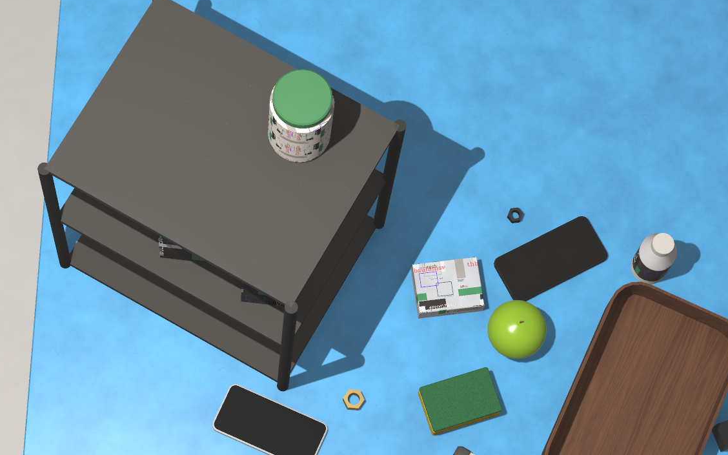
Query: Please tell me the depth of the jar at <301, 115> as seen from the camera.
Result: 2.75m
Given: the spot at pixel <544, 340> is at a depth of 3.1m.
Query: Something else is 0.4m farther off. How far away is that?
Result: 3.5m
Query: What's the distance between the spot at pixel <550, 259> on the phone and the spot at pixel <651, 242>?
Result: 0.15m
